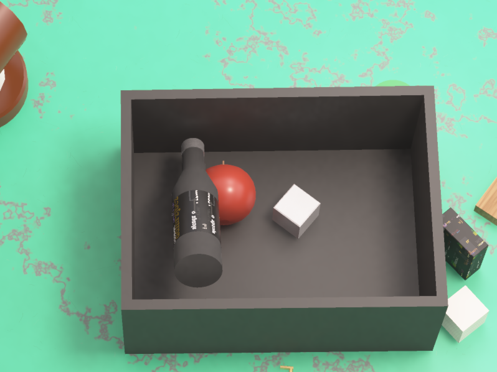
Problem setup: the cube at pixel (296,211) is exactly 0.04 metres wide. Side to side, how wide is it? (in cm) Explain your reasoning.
Actual span = 4.0 cm, as given
Answer: 4.0 cm
